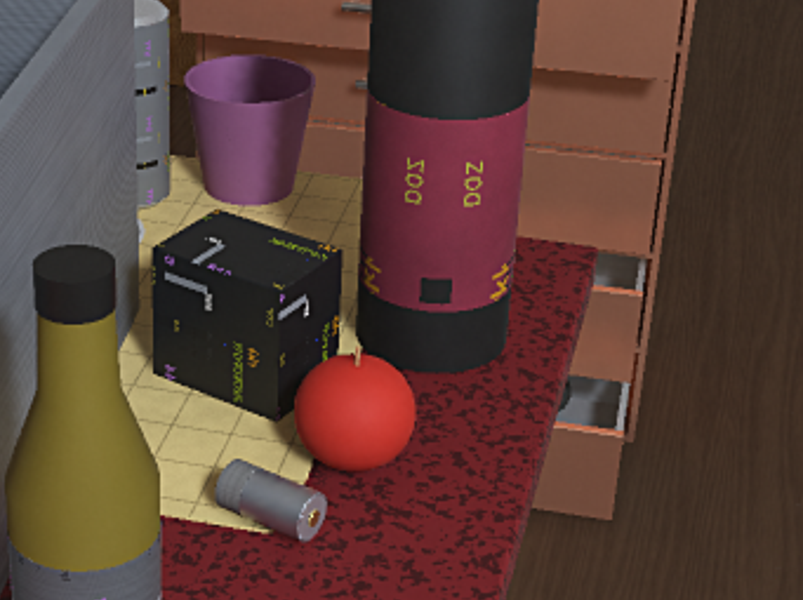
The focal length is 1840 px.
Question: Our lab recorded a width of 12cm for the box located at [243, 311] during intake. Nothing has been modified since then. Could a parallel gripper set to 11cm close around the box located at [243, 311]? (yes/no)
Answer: no

